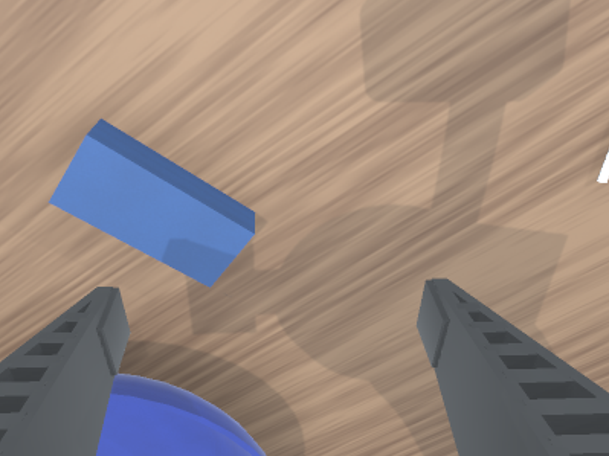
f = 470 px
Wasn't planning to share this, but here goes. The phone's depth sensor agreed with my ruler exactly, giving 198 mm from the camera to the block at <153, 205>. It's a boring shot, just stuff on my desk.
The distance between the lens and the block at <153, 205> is 198 mm.
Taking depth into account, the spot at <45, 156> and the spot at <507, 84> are 205 mm apart.
